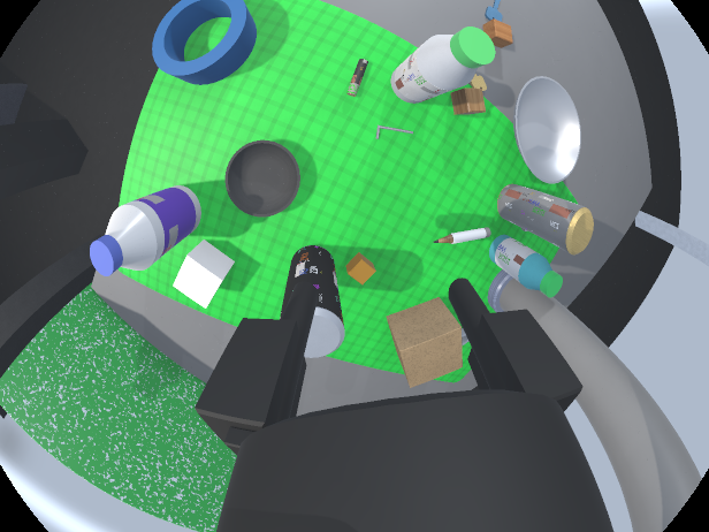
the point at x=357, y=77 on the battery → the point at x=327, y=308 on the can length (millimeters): 228
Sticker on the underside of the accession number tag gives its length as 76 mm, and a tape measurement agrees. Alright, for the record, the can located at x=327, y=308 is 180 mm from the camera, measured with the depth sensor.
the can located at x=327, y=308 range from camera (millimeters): 180
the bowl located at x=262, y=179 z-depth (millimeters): 243
